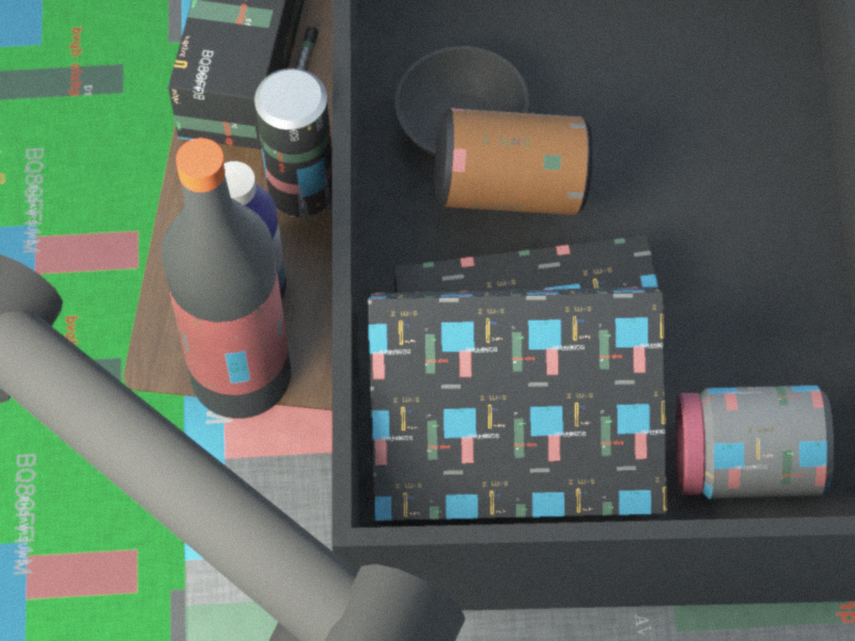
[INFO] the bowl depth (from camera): 1.93 meters
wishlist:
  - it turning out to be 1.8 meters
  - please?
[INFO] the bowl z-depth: 1.93 meters
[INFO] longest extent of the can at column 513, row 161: 0.12 meters
